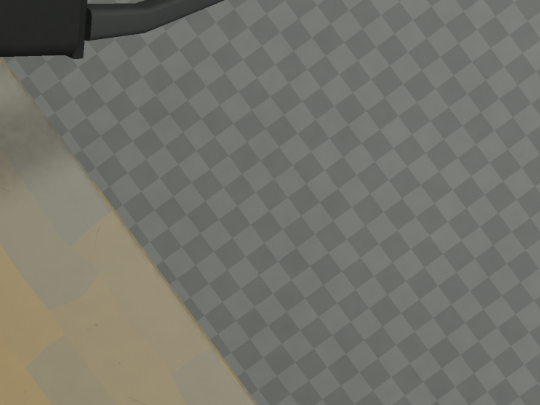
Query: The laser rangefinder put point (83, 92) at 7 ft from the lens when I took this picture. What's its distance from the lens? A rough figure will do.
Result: 7 ft
